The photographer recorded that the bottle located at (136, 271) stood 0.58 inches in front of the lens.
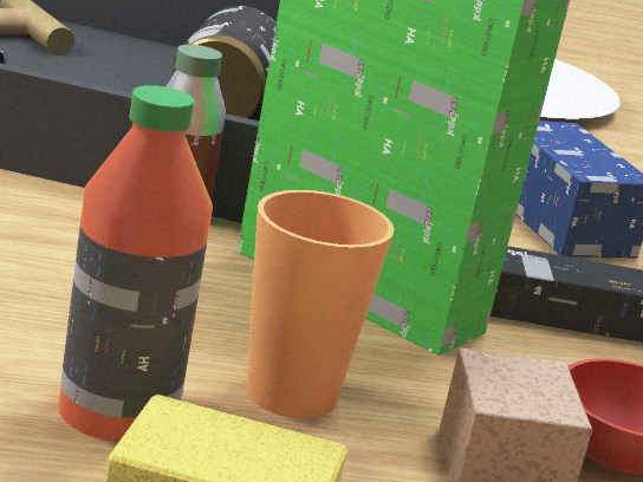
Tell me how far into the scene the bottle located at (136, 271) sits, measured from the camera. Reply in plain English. That 0.58 inches doesn't fit this picture. I'd estimate 28.1 inches.
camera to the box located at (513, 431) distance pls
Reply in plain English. Close to 29.2 inches.
